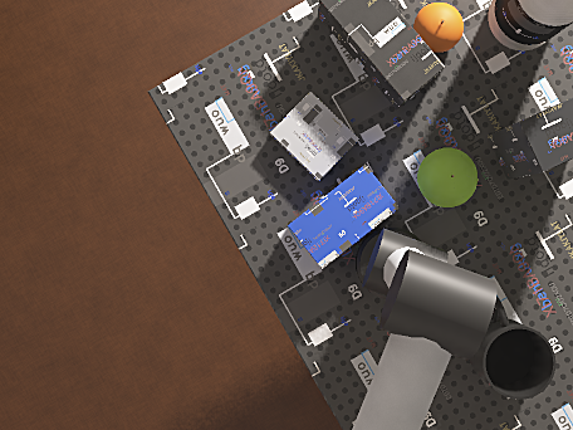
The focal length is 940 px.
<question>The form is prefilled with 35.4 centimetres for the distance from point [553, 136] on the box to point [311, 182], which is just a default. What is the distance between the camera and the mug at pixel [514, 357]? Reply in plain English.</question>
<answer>Relative to the camera, the mug at pixel [514, 357] sits at a depth of 119.3 centimetres.</answer>
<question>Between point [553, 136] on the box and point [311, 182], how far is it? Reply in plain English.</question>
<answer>The Euclidean distance from point [553, 136] on the box to point [311, 182] measures 31.8 centimetres.</answer>
